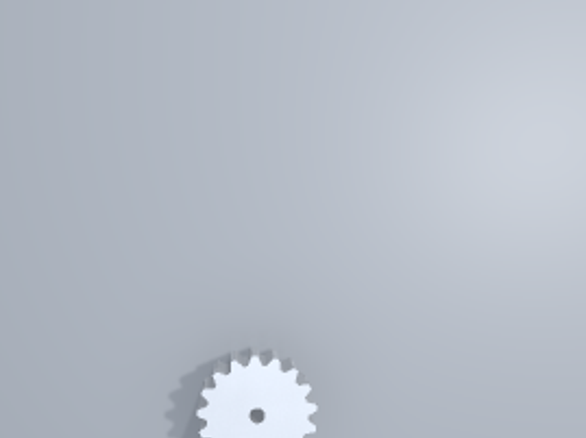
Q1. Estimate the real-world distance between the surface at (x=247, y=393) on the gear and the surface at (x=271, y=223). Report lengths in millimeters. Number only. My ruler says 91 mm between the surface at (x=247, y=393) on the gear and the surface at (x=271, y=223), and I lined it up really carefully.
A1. 91

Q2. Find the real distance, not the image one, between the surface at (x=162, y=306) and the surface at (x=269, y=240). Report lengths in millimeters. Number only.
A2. 67

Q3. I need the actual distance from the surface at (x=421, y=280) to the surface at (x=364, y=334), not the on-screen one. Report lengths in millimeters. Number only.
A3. 42

